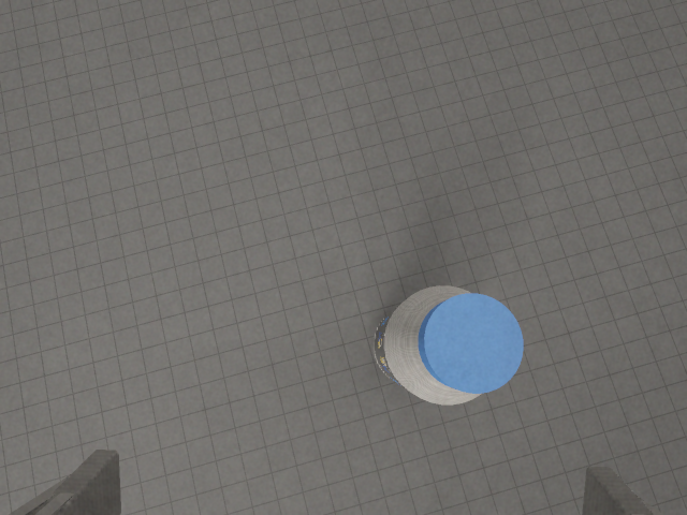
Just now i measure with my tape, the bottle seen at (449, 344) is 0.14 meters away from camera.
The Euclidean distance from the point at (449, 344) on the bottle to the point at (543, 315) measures 0.16 meters.
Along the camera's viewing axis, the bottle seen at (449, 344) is 0.14 meters out.
